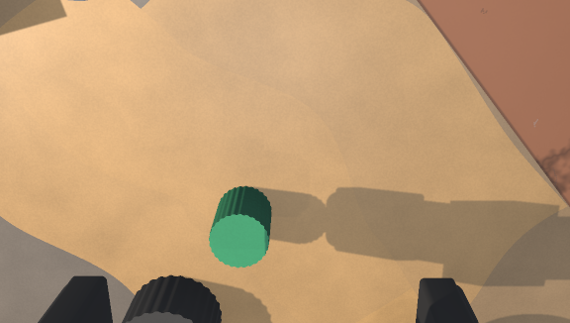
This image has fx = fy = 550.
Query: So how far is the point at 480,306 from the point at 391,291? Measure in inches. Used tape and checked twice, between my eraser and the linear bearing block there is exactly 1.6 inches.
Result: 1.7 inches
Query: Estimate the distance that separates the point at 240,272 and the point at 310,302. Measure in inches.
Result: 1.4 inches
